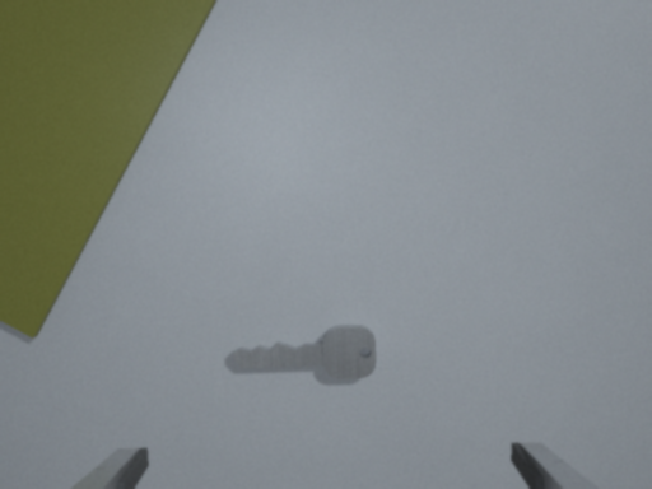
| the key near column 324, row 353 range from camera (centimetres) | 17 |
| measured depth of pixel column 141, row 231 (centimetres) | 17 |
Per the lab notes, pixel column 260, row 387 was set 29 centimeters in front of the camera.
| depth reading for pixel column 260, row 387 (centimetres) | 29 |
